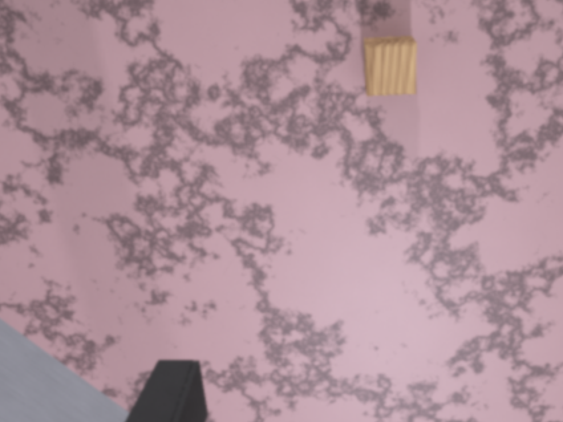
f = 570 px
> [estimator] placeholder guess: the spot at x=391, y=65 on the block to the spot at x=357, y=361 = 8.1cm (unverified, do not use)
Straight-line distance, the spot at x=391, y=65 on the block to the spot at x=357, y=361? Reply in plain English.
Straight line: 26cm.
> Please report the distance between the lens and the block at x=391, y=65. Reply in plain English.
Around 34.6cm.
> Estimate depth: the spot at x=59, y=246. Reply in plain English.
46.3cm.
